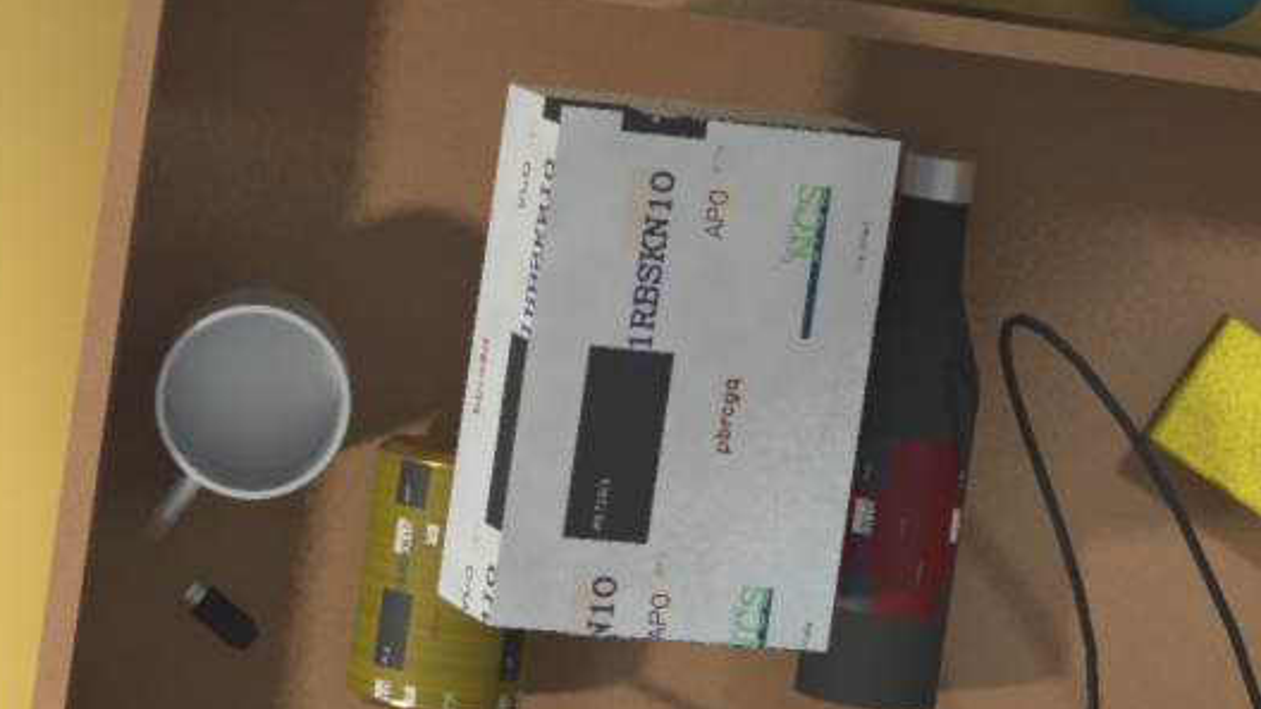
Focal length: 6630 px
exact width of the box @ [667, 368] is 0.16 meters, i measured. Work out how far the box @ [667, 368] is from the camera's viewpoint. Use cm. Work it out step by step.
Real size ≈ 16.0 cm (from the question)
Edge pixels: (474, 345), (860, 399)
Apparent size = √((860 - 474)² + (399 - 345)²) = 390 px
Depth = focal length · real size / apparent size = 6630 · 16.0 / 390 = 272.0 cm
